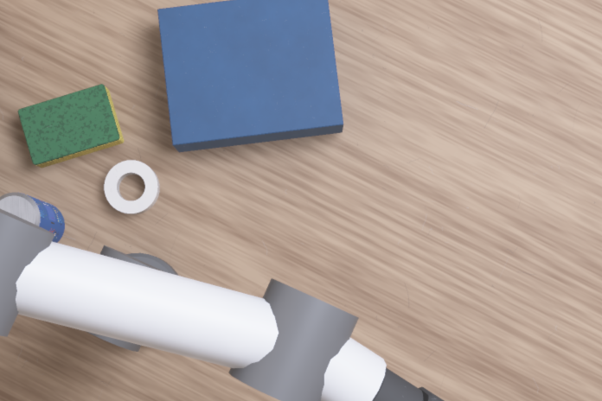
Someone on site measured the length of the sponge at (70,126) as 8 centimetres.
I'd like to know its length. 8 centimetres.
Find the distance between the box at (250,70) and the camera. About 104 centimetres.
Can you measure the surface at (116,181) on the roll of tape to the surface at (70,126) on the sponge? About 6 centimetres.
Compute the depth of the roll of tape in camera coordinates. About 107 centimetres.
